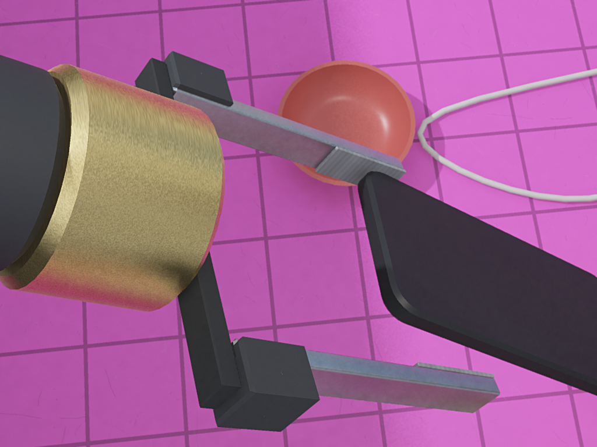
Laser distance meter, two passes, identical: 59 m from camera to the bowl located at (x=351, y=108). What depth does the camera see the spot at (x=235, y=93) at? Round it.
59cm
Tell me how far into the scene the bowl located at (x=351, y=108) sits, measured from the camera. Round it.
59 m can't be right. It looks like about 59cm.
